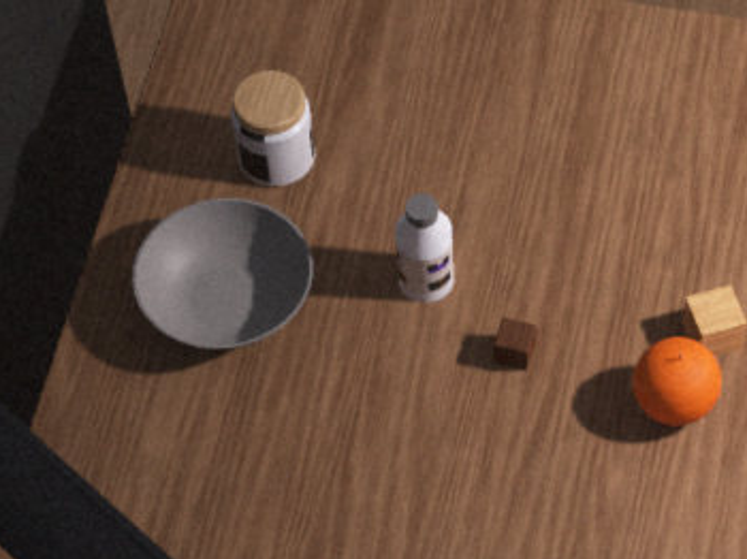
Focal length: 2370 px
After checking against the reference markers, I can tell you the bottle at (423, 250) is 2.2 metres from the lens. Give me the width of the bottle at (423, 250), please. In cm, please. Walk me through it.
Distance ≈ 220.0 cm (given)
Edges: (398, 248), (451, 248)
Size in the image = 451 − 398 = 53 px
True size = distance × size in the image ÷ focal length = 220.0 × 53 ÷ 2370 = 4.9 cm
